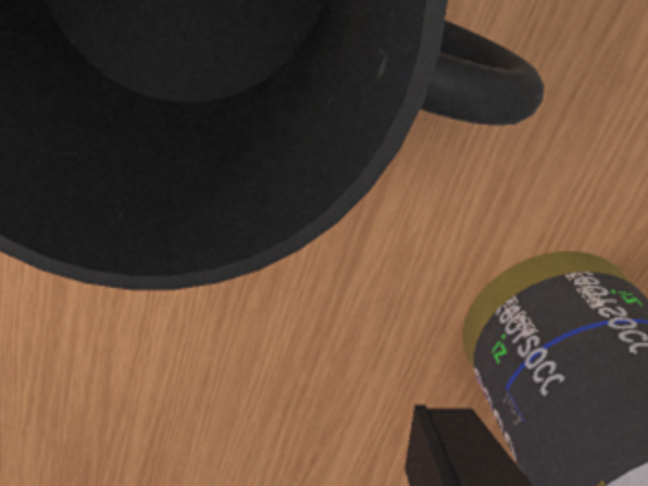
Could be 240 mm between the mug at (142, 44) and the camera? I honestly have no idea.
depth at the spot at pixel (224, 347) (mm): 255
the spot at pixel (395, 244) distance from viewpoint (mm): 242
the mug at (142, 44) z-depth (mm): 196
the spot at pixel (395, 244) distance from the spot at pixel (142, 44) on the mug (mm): 109
